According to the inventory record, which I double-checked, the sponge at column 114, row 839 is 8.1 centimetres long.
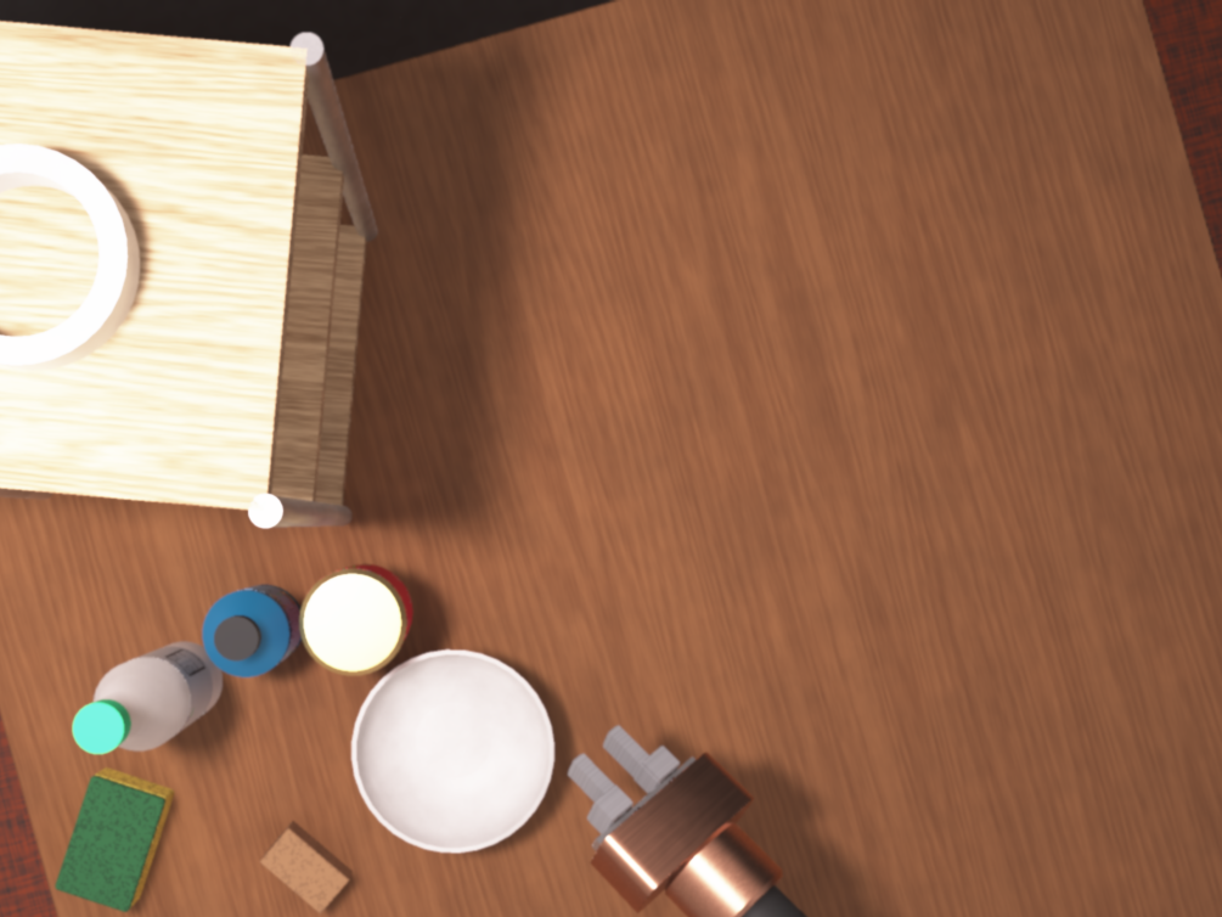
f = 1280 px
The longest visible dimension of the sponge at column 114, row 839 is 8.1 centimetres.
